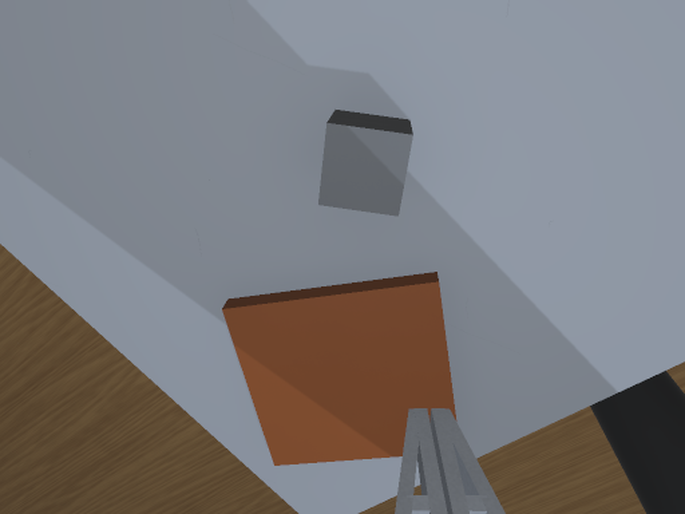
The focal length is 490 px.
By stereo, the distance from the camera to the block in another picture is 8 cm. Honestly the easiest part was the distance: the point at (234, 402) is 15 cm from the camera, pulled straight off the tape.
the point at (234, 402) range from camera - 15 cm
